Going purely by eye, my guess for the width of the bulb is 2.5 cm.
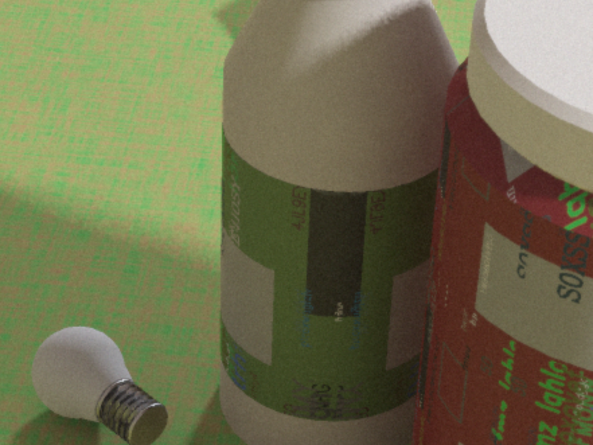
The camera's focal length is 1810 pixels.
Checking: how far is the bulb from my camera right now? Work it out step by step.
True size: about 1.7 cm
Endpoints: (88, 418), (118, 350)
Apparent size = sqrt((118 - 88)^2 + (418 - 350)^2) = 74 px
Depth = focal length * true size / apparent size = 1810 * 1.7 / 74 = 41.6 cm
